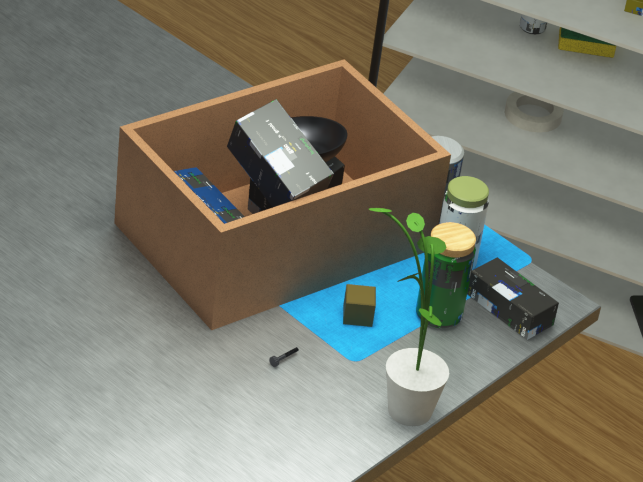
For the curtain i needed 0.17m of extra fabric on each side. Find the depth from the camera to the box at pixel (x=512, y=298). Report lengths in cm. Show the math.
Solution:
Physical size ≈ 13.2 cm
Edge pixels: (473, 269), (550, 326)
Apparent size = √((550 − 473)² + (326 − 269)²) = 96 px
Focal length ≈ 2080 px
Depth = focal length × physical size / apparent size = 2080 × 13.2 / 96 = 286.0 cm
